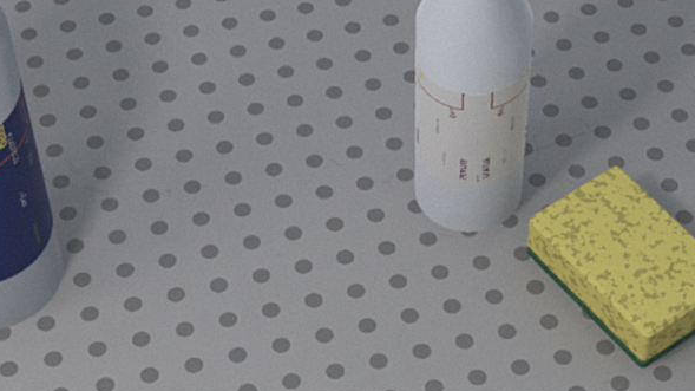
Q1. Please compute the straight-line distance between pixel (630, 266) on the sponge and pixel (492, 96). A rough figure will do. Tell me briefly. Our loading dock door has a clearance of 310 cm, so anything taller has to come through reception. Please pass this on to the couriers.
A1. Roughly 12 cm.

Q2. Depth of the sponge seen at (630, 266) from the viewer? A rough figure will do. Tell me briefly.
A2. Roughly 104 cm.

